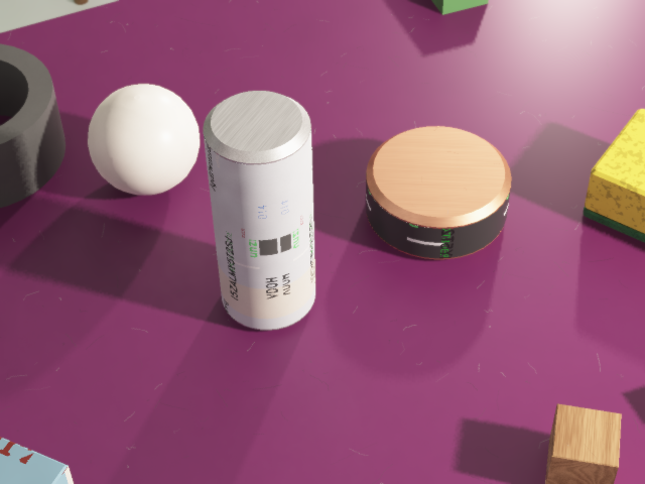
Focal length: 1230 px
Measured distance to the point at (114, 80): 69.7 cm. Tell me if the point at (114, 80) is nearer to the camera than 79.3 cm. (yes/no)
Yes

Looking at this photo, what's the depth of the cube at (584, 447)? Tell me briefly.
The depth is 49.4 cm.

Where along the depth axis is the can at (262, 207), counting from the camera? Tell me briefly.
That's 50.8 cm.

